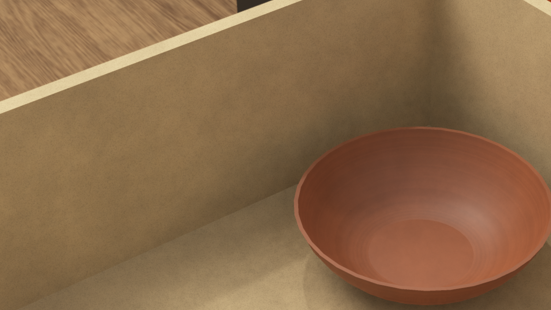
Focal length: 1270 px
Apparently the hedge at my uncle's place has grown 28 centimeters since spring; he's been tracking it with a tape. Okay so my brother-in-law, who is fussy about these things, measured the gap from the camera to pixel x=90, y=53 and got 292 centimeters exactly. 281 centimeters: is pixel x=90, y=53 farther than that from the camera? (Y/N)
Y
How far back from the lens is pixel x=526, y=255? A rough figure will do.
That's 99 centimeters.
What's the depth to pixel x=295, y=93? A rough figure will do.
It's 107 centimeters away.
